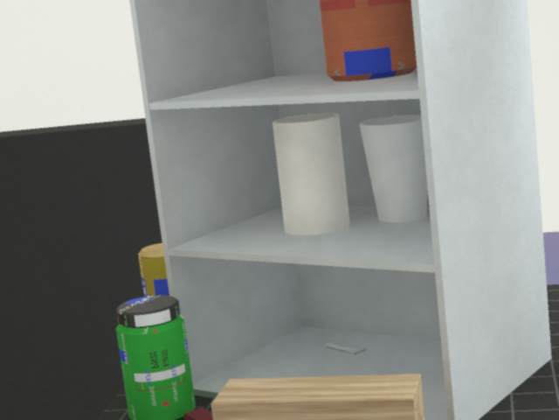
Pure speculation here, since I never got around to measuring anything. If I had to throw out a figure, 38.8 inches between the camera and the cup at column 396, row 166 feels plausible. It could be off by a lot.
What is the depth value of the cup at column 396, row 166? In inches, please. 42.4 inches.
